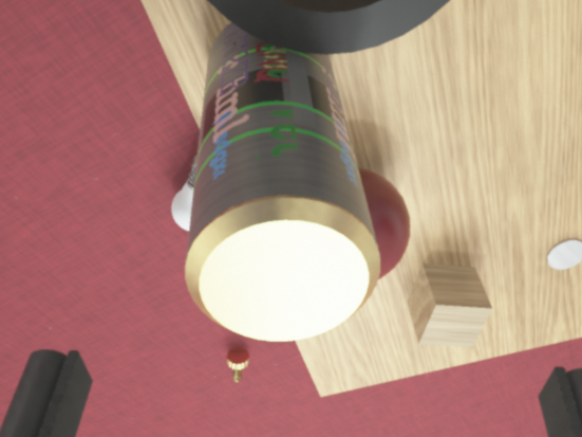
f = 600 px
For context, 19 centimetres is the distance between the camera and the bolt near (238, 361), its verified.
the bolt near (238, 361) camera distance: 19 centimetres
